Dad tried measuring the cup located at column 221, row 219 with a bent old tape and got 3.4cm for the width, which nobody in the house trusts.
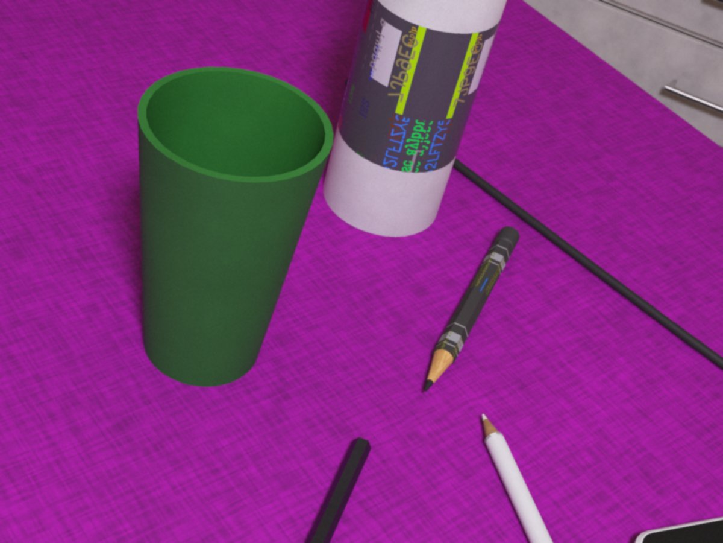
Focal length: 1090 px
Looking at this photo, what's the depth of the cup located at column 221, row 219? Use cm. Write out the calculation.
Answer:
Actual span ≈ 6.0 cm
Edges: (140, 228), (304, 224)
Span in pixels = √((304 − 140)² + (228 − 224)²) = 164 px
Distance from the camera = focal length × actual span ÷ span in pixels = 1090 × 6.0 ÷ 164 = 39.9 cm
